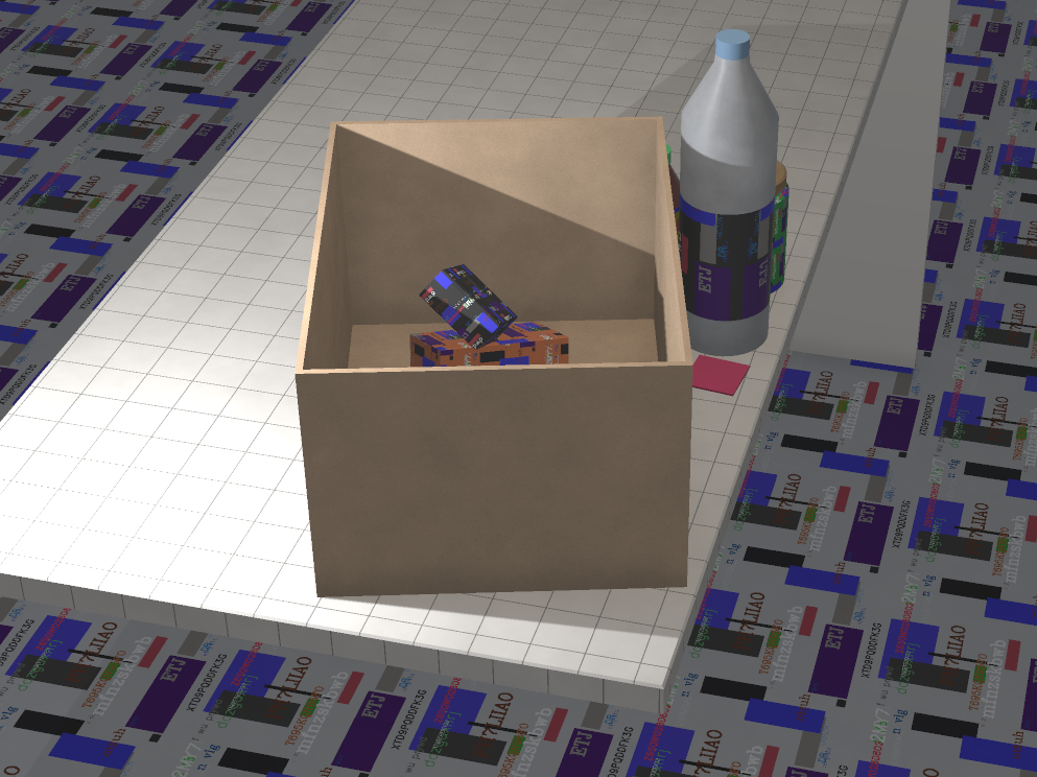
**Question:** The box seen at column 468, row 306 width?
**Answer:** 0.07 meters

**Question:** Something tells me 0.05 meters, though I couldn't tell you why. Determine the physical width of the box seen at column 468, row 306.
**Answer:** 0.07 meters

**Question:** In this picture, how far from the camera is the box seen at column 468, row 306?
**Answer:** 1.8 meters

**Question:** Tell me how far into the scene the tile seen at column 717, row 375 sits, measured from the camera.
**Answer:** 2.02 meters

